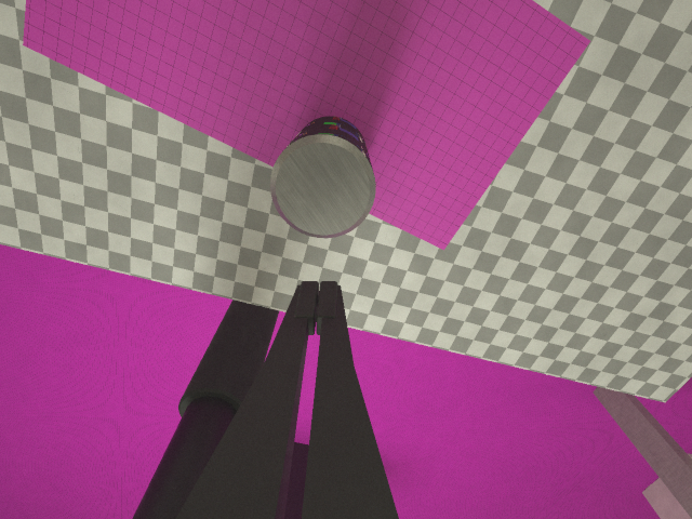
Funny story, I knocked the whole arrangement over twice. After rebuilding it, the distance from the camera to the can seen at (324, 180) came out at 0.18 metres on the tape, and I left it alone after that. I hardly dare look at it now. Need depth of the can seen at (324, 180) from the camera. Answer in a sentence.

The camera is 0.18 metres from the can seen at (324, 180).

